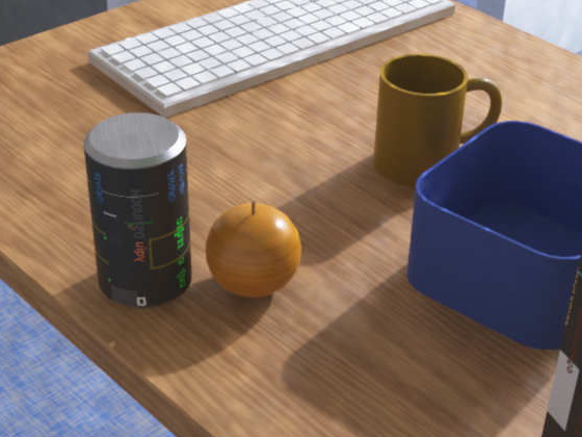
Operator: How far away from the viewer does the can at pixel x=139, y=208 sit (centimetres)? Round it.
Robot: About 73 centimetres.
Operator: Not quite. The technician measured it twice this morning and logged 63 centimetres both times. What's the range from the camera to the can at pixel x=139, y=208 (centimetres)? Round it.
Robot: 63 centimetres.
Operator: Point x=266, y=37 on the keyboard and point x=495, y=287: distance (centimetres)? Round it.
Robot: About 37 centimetres.
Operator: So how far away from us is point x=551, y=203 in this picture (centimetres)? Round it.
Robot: About 75 centimetres.
